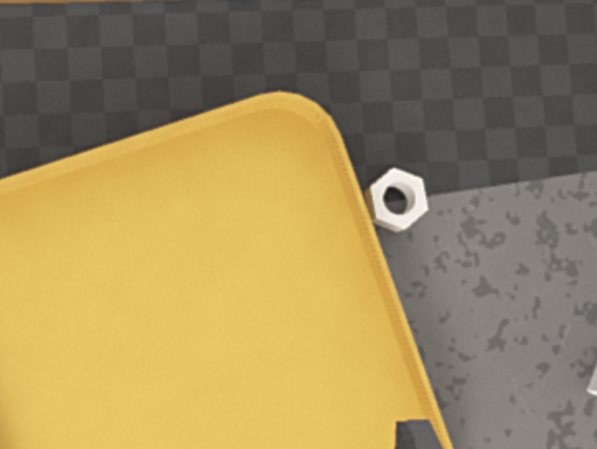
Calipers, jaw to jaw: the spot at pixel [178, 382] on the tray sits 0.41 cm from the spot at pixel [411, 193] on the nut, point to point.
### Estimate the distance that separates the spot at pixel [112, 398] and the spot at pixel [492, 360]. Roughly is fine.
Approximately 19 cm.

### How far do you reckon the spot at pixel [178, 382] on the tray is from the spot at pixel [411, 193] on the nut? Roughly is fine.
Roughly 14 cm. The 0.41 cm figure must have the wrong number or unit.

